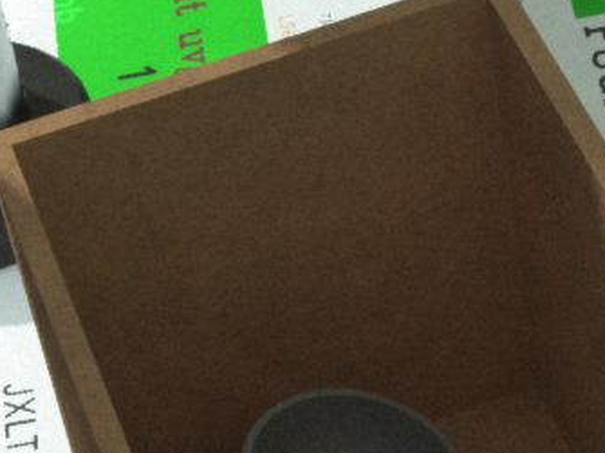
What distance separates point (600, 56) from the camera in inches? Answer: ~56.2 inches
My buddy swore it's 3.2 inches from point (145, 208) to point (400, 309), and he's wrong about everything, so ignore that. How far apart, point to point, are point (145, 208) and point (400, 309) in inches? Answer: ~5.2 inches
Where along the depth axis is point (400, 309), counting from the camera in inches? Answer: ~48.5 inches
